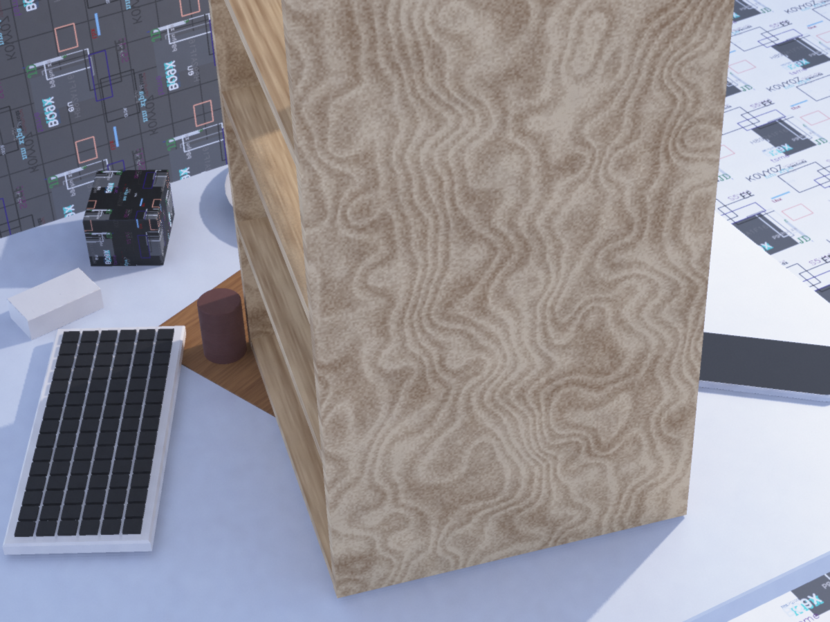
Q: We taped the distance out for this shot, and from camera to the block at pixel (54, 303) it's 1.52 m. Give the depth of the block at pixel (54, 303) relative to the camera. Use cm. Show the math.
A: Distance ≈ 152.0 cm, as given
Answer: 152.0 cm
